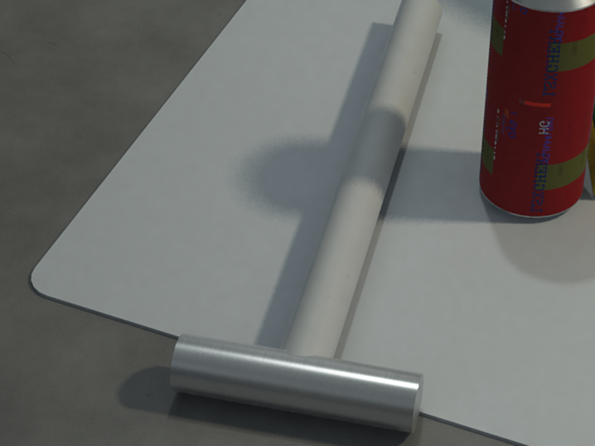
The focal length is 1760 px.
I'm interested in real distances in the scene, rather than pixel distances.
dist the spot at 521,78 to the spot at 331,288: 13.4 cm.
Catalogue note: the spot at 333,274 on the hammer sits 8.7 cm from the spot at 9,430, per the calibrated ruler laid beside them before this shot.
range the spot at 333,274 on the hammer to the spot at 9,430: 8.7 cm.
